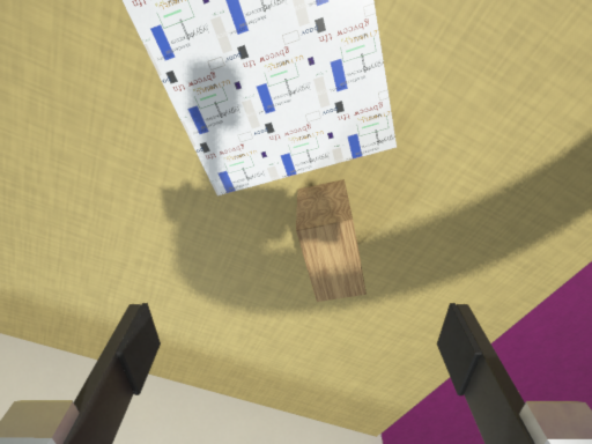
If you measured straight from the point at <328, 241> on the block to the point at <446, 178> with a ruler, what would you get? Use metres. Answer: 0.164 m
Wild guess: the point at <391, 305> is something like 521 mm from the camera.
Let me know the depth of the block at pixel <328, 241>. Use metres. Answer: 0.329 m
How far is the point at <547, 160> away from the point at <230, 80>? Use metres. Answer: 0.346 m
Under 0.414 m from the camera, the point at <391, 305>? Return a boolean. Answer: false
